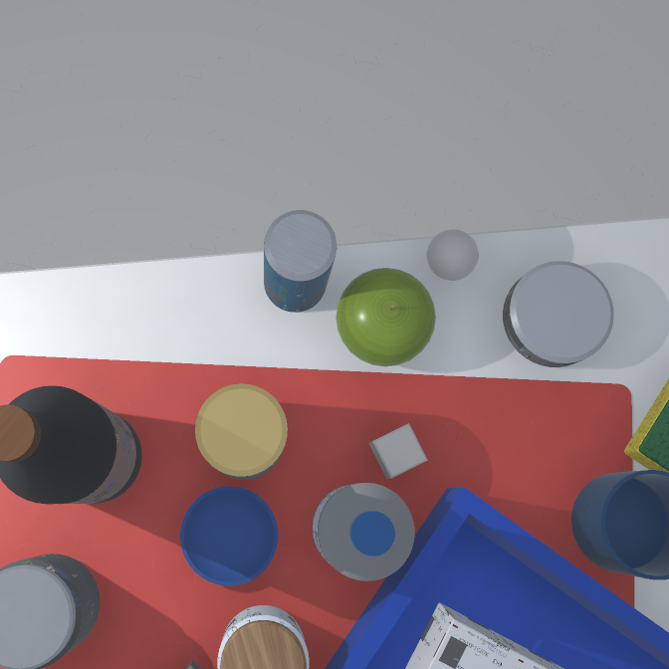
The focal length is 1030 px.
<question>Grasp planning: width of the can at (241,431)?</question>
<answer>6.5 cm</answer>
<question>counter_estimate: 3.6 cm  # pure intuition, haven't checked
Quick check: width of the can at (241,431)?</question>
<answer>6.5 cm</answer>
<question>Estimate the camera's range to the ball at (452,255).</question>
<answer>83.9 cm</answer>
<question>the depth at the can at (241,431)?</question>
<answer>73.2 cm</answer>
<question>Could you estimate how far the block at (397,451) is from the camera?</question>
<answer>81.9 cm</answer>
